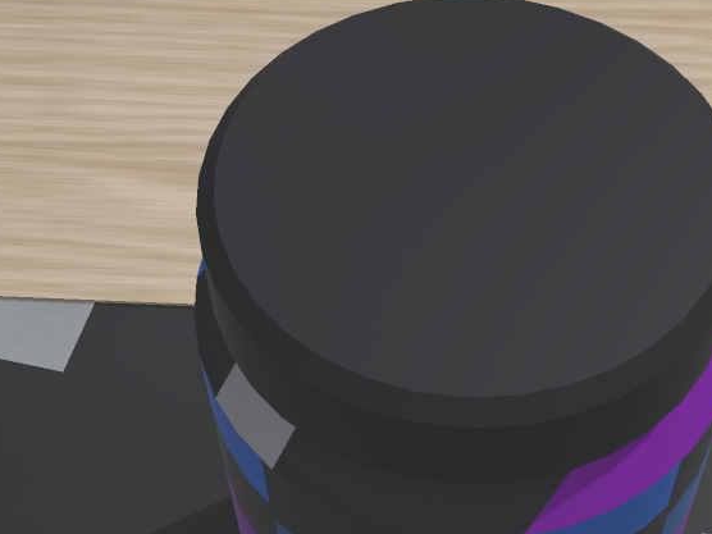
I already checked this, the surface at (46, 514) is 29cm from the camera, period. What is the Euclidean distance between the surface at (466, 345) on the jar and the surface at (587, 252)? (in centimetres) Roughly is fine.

2cm

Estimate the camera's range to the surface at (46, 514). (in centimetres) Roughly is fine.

29cm

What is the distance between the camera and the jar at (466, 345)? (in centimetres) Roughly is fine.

16cm

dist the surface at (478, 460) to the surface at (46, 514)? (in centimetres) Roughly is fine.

15cm

